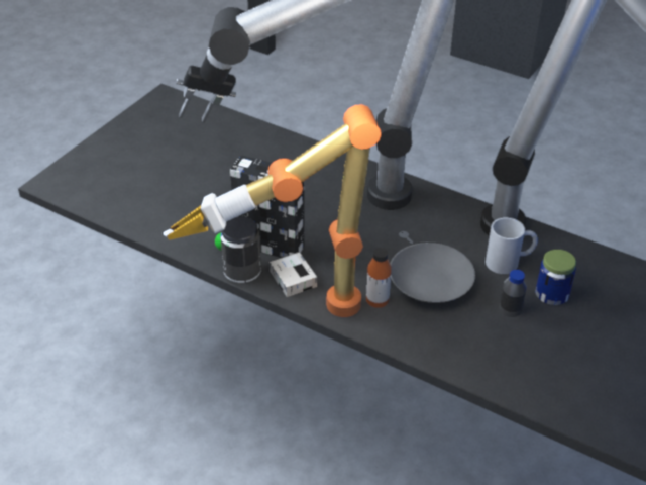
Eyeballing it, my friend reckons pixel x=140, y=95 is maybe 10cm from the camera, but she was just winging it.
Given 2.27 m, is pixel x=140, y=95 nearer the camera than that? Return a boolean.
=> False
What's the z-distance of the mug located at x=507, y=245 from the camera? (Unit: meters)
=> 2.05 m.
